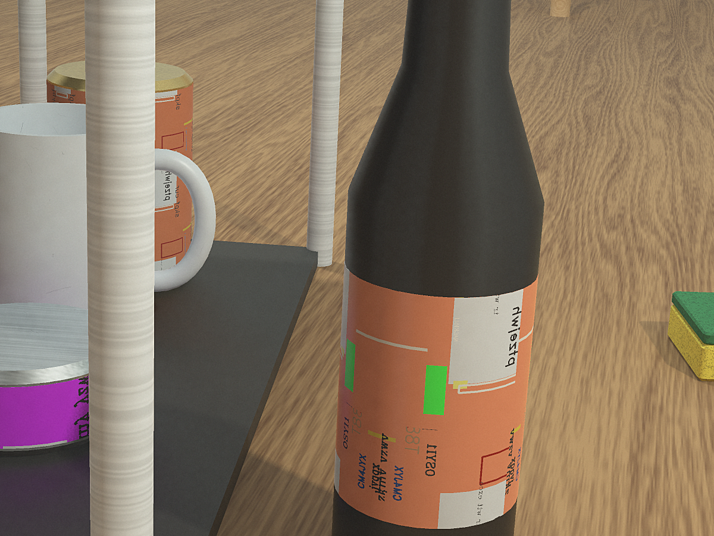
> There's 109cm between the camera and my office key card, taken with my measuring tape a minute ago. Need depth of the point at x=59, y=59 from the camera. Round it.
approx. 143cm
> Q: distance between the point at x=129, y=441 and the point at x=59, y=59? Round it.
approx. 116cm
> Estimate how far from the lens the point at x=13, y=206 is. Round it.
approx. 61cm
